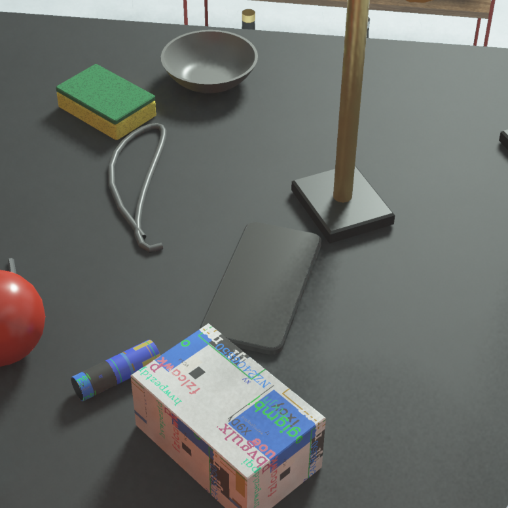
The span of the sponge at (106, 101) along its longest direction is 9.3 cm.
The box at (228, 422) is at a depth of 77.1 cm.
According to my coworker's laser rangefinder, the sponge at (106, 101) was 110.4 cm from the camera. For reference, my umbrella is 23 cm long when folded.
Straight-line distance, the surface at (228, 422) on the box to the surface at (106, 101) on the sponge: 44.8 cm.
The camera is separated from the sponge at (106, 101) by 110.4 cm.
